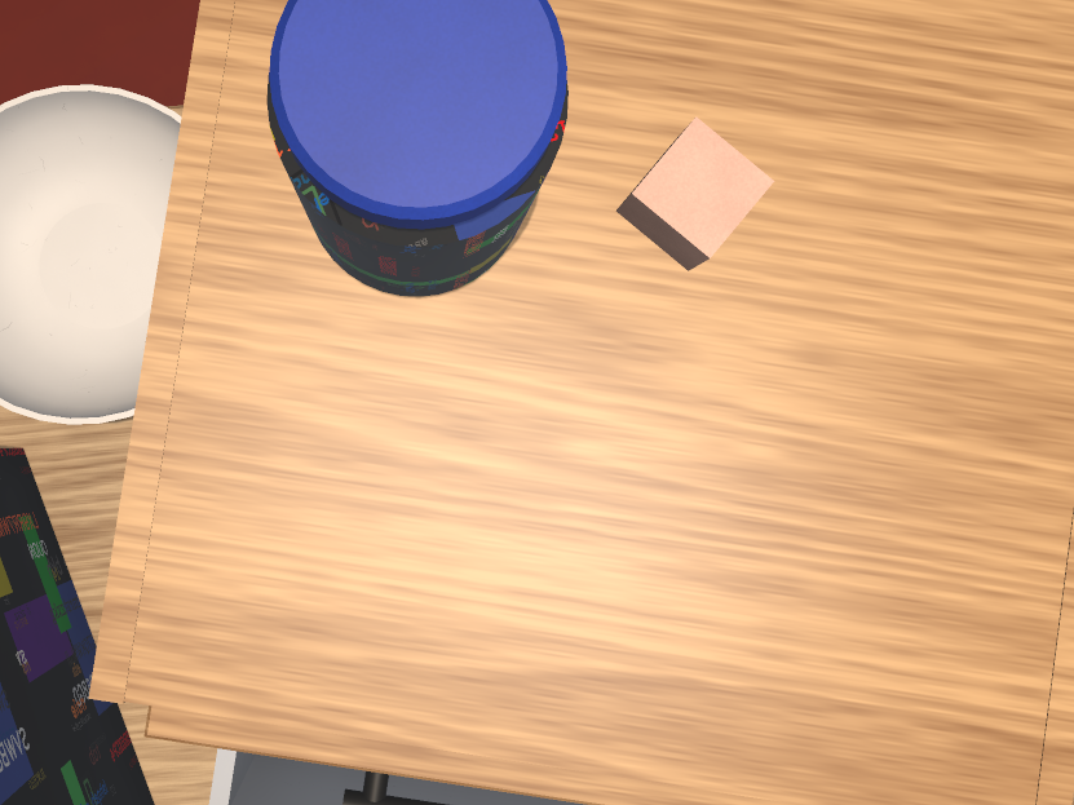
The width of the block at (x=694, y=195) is 2.6 centimetres.
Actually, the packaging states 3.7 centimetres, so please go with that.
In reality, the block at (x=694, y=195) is 3.7 centimetres wide.
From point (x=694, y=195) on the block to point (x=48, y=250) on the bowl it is 59.5 centimetres.
